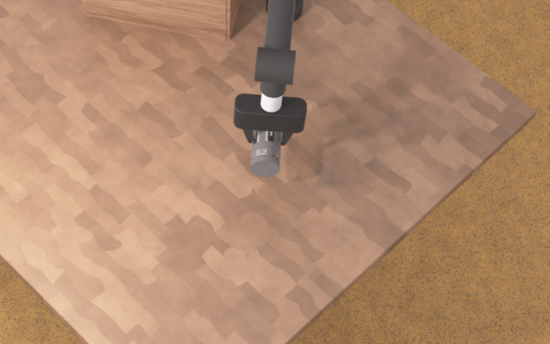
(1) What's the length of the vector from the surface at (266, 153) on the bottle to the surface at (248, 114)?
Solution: ~0.11 meters
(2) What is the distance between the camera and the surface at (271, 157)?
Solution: ~2.49 meters
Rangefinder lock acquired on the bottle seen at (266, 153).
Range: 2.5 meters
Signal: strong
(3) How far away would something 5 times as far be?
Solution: 12.5 meters
